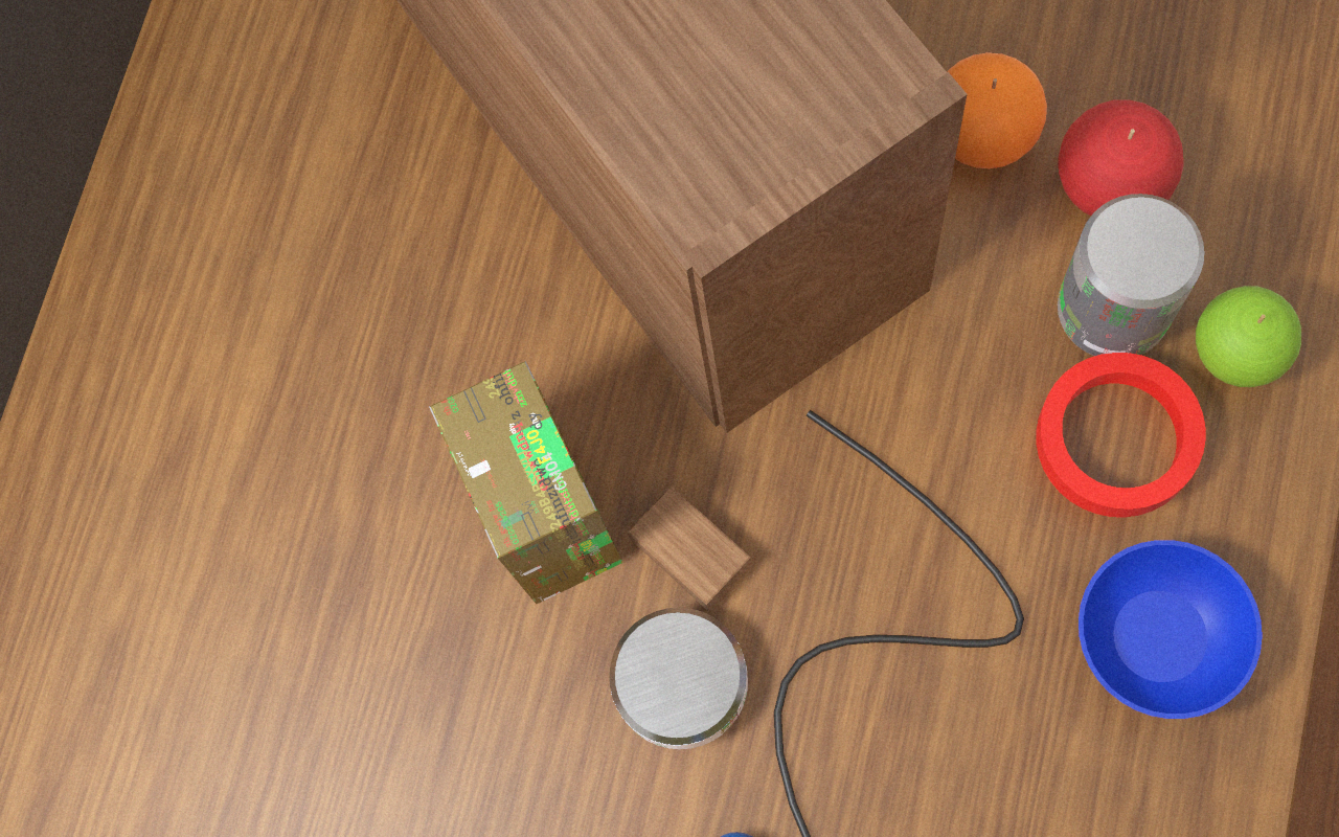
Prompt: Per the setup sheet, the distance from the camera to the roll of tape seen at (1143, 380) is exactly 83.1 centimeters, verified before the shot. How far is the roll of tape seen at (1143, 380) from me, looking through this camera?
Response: 83.1 centimeters

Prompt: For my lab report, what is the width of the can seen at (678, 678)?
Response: around 6.2 centimeters

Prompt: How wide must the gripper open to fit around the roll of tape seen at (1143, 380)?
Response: around 7.3 centimeters

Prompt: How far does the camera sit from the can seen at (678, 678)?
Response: around 79.8 centimeters

